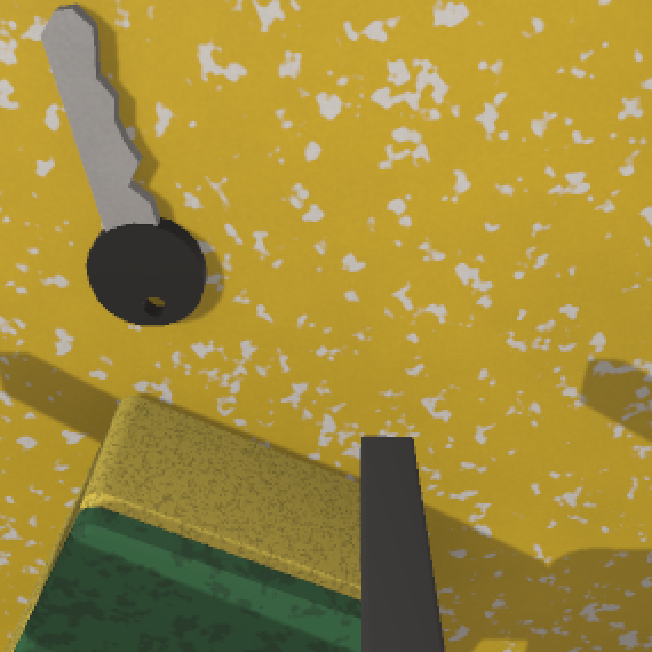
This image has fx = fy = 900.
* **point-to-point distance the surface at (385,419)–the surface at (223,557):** 0.042 meters
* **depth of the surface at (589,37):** 0.132 meters
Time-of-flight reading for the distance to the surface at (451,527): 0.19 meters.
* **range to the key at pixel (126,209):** 0.149 meters
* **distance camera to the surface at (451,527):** 0.19 meters
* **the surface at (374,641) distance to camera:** 0.086 meters
